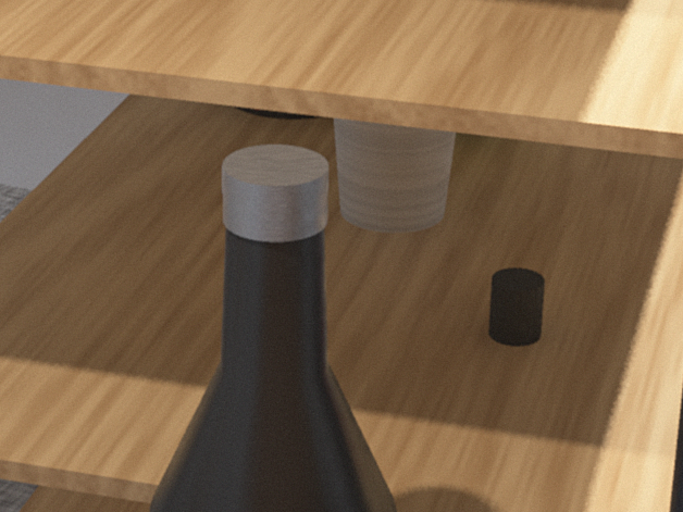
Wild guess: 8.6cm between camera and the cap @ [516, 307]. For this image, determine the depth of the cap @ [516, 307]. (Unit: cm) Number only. 77.9
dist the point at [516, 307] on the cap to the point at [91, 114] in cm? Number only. 249
